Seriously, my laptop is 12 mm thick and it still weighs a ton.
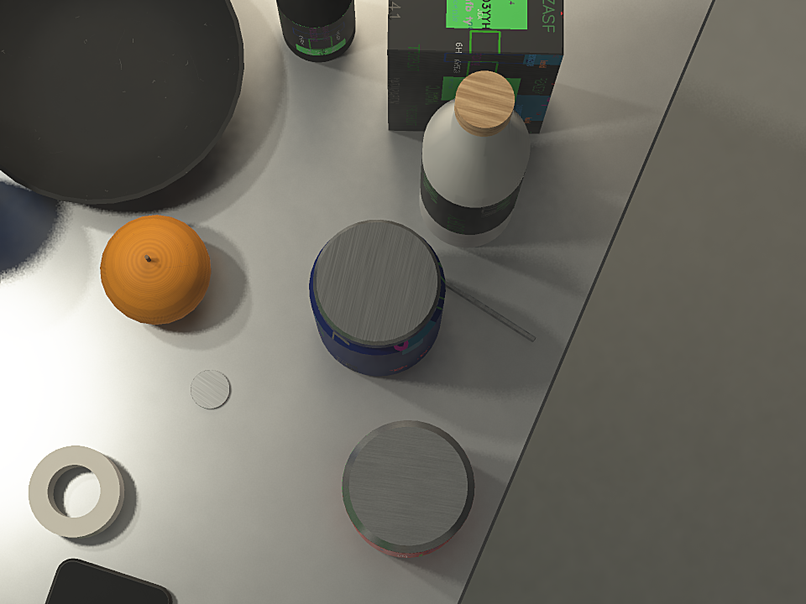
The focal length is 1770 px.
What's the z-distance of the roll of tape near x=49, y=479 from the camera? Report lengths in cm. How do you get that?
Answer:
True span ≈ 5.8 cm
Edges: (30, 482), (123, 501)
Span in the image = √((123 − 30)² + (501 − 482)²) = 95 px
Depth = focal length × true span / span in the image = 1770 × 5.8 / 95 = 108.1 cm
